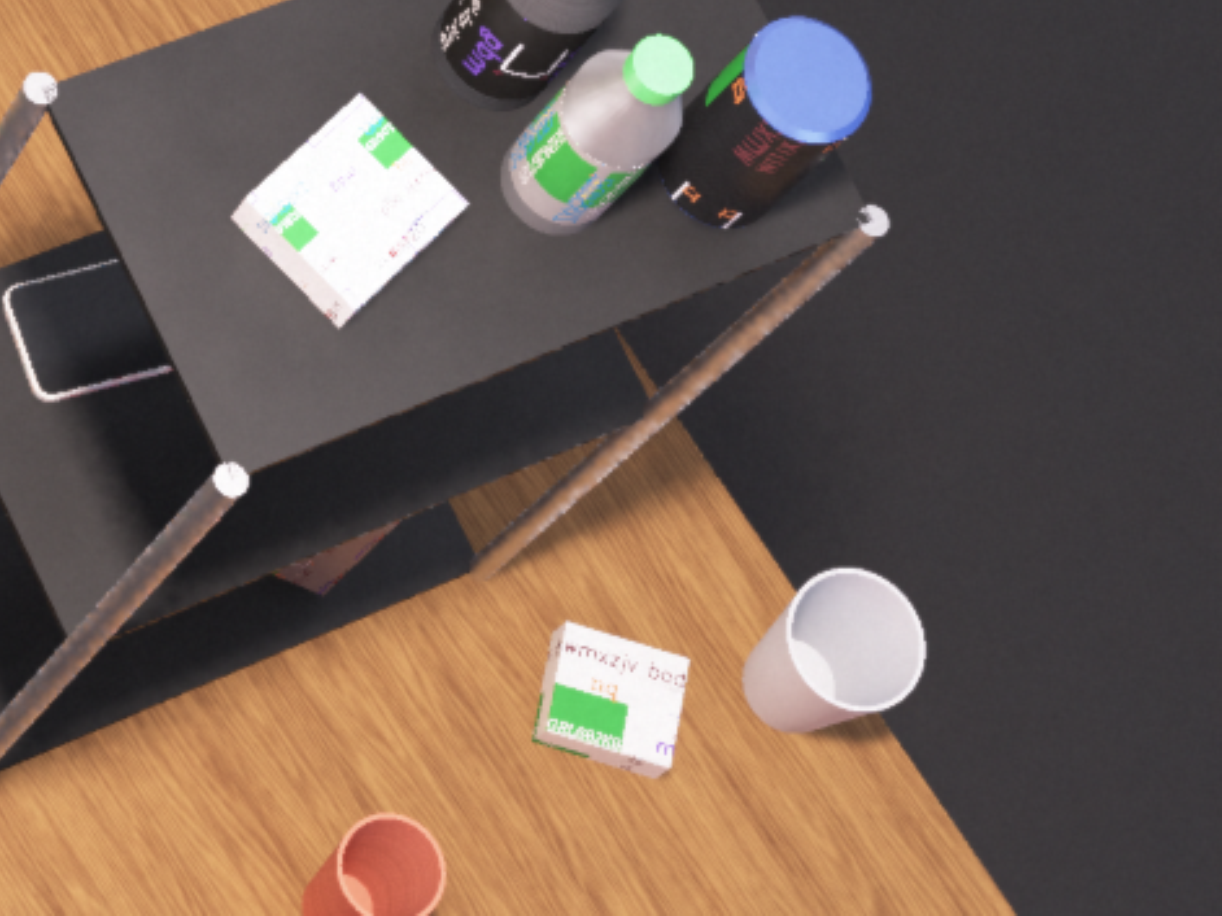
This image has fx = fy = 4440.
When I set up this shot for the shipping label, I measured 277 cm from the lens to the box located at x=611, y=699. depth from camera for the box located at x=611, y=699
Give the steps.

Distance from the camera: about 277.0 cm (your figure)
So the depth is 277.0 cm.
